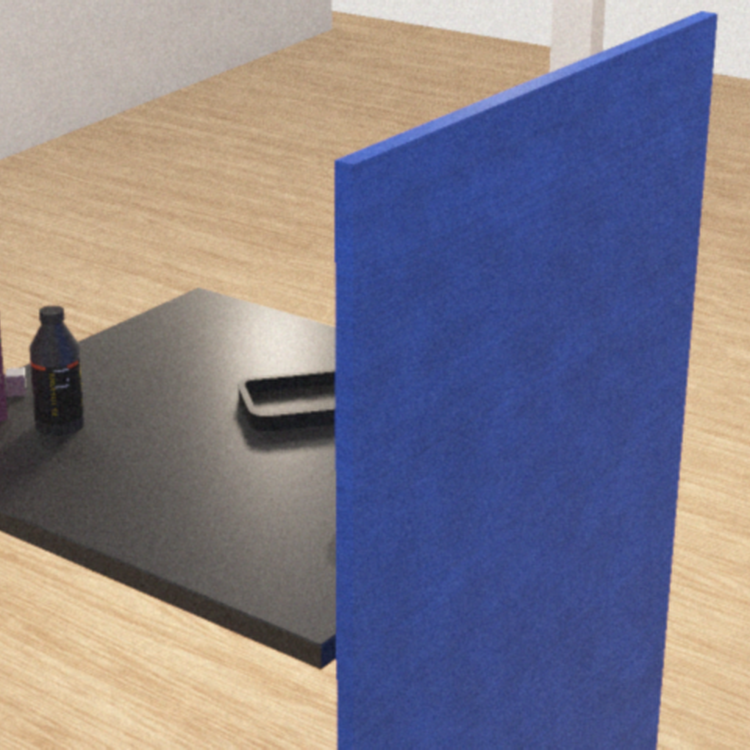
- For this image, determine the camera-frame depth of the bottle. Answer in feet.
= 7.1
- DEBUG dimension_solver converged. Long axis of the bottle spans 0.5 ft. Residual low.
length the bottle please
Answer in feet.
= 0.5
